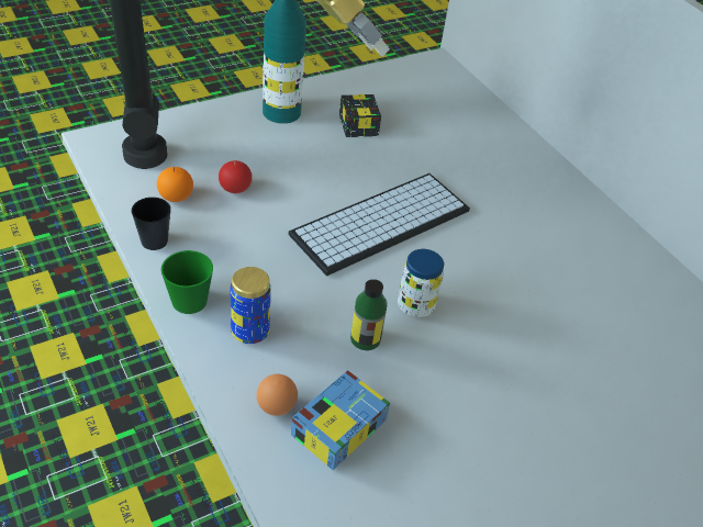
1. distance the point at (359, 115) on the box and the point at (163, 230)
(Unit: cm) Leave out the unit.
54
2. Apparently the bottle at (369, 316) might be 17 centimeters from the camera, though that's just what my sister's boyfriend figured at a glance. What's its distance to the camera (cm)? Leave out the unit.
135
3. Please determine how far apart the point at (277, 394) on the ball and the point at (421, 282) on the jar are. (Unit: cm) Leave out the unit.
32
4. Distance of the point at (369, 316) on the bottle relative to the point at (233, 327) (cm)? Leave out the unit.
23
